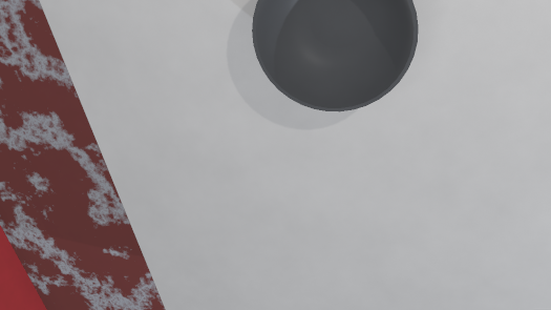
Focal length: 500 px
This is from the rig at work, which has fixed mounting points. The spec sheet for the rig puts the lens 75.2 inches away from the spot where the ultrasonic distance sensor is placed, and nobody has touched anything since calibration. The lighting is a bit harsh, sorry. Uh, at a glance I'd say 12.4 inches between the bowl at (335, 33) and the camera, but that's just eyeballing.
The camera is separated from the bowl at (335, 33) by 16.3 inches.
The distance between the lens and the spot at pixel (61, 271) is 81.5 inches.
